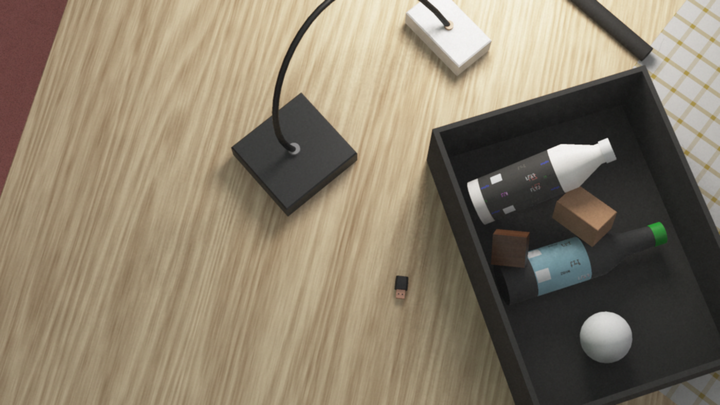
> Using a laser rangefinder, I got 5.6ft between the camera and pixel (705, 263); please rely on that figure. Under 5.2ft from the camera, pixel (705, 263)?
nope
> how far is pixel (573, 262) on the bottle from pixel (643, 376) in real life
0.7ft
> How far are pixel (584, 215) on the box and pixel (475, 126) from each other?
0.7ft
